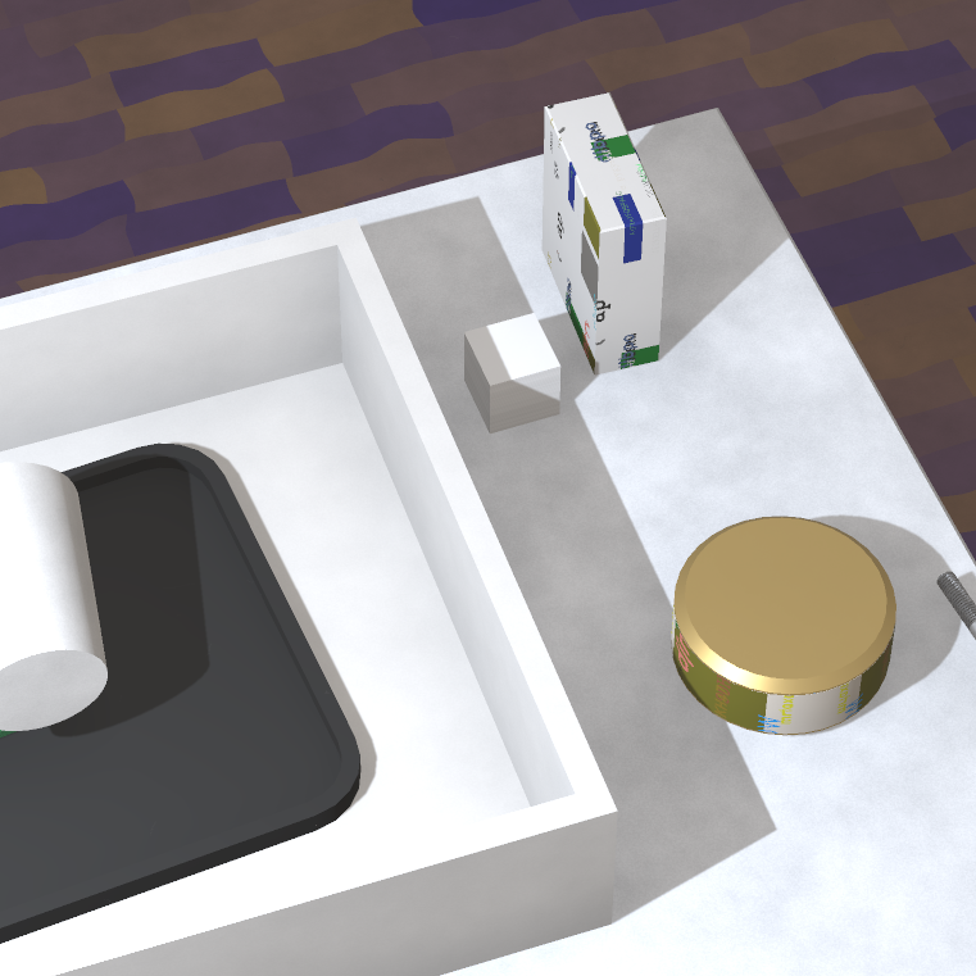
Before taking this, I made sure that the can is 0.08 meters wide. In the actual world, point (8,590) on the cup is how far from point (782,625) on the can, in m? 0.28 meters
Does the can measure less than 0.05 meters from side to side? no
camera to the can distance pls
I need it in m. 1.32 meters.
